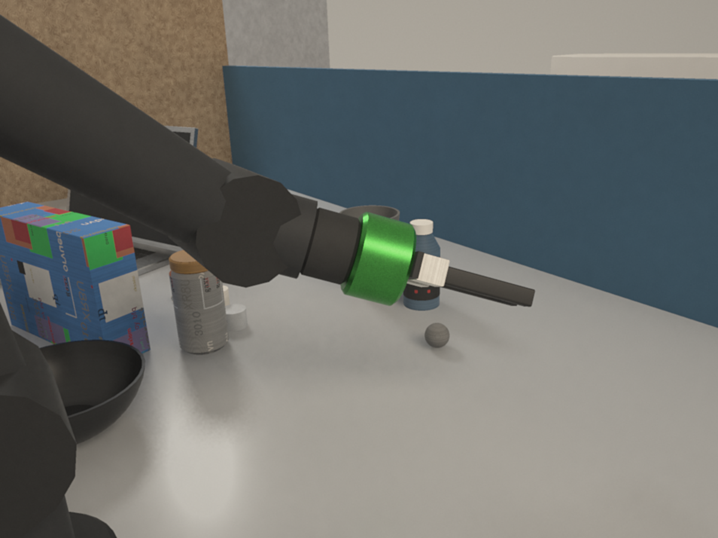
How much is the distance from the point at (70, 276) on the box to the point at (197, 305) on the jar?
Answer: 15 centimeters
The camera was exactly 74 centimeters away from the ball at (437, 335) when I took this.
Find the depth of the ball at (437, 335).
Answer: 74 centimeters
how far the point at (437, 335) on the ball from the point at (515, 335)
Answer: 11 centimeters
